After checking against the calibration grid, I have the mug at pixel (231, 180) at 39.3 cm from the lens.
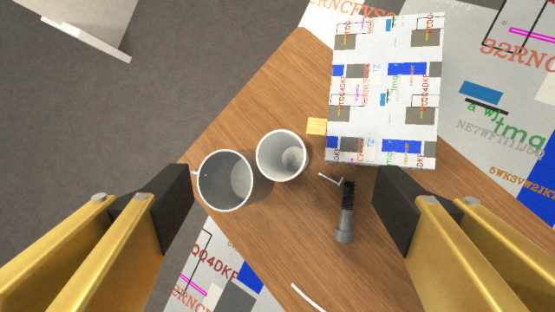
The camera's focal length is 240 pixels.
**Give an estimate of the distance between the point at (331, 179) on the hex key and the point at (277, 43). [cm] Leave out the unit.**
89.5

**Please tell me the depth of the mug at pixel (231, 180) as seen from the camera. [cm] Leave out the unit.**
39.3

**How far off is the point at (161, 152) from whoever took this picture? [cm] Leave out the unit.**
118.9

